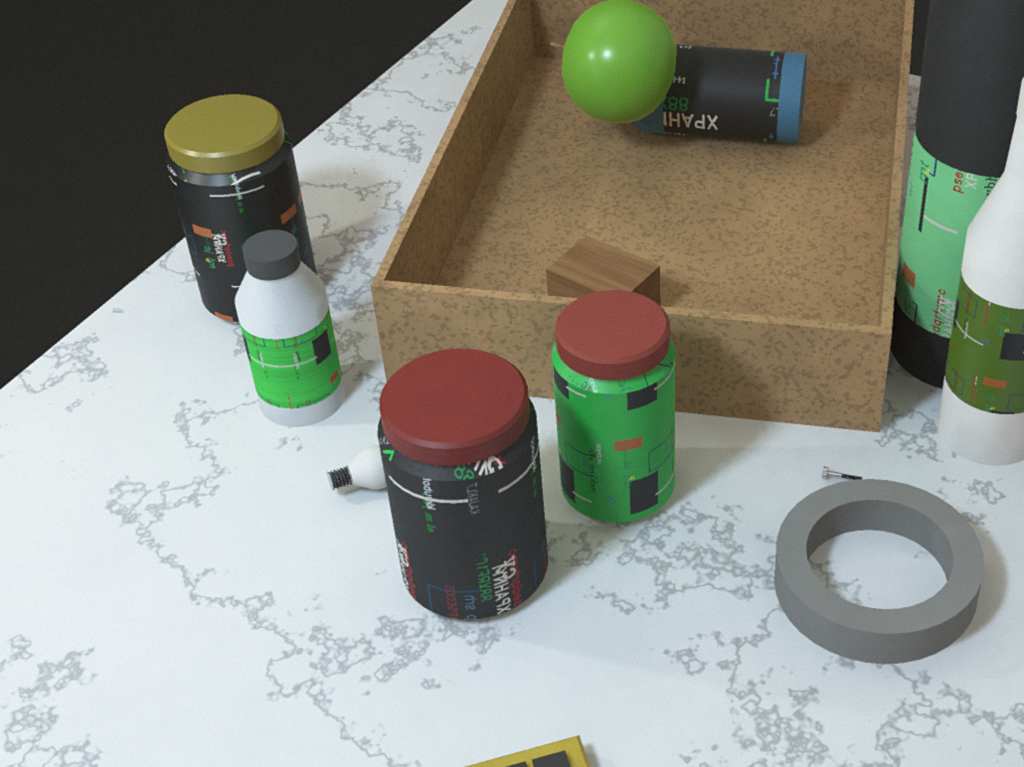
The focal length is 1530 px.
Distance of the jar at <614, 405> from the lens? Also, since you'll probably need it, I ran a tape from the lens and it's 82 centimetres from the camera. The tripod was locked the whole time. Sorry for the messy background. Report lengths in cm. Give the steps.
Distance ~ 82.0 cm (as stated)
Answer: 82.0 cm
